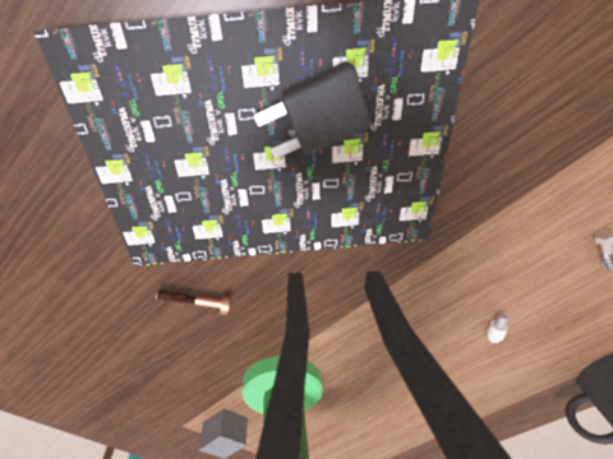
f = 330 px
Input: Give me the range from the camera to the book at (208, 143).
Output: 20.3 centimetres or so.
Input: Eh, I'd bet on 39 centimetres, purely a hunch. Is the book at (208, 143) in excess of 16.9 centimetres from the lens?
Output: yep
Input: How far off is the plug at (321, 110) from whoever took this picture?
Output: Somewhere near 18 centimetres.
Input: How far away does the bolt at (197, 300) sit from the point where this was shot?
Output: About 28.1 centimetres.
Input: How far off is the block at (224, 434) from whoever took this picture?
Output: About 38.2 centimetres from the camera.
